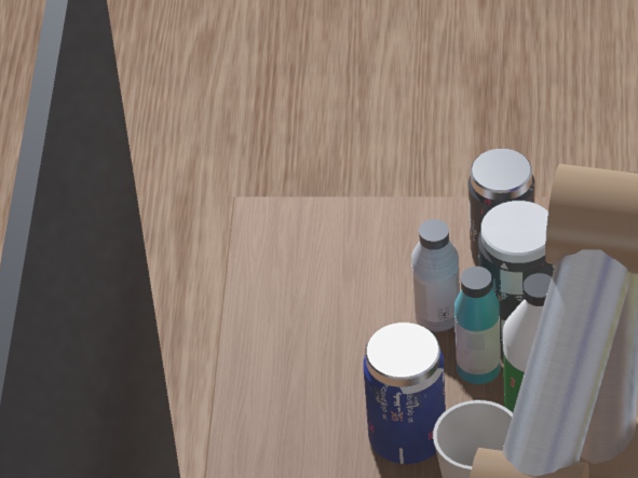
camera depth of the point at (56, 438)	2.6 m
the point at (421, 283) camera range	2.9 m
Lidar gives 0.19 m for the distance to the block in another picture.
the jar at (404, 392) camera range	2.7 m
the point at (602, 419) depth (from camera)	2.5 m
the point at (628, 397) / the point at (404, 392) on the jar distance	0.3 m
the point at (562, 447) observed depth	2.4 m
